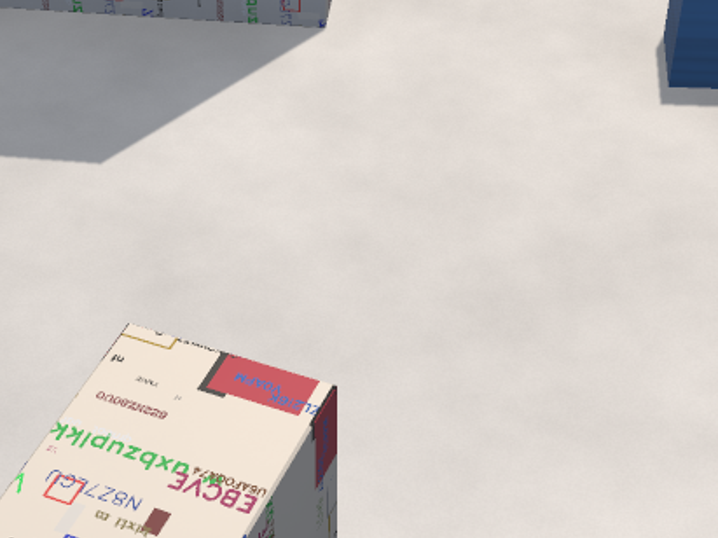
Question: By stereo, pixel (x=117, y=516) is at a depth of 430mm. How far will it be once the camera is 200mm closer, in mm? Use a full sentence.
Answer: Going by the figure you gave, it's 230mm.

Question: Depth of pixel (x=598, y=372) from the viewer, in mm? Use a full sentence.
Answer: Pixel (x=598, y=372) has a depth from the camera of 587mm.

